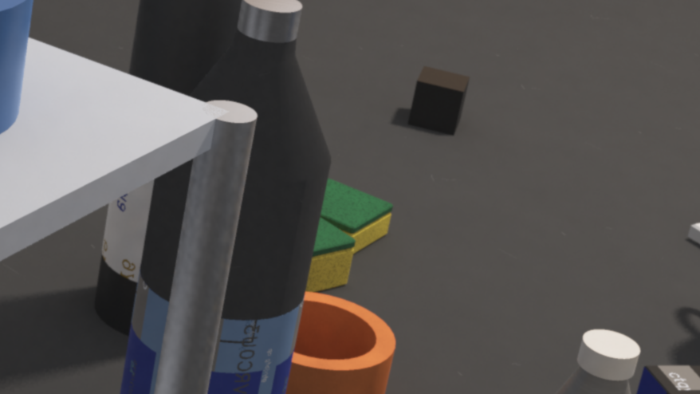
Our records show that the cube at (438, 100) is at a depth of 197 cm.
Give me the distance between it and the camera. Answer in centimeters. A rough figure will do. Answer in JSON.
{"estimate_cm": 197}
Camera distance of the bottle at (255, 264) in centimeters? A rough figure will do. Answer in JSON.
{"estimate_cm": 113}
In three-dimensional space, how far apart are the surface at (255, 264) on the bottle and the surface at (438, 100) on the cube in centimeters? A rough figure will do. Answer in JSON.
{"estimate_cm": 86}
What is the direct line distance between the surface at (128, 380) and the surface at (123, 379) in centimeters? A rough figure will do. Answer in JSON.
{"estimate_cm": 1}
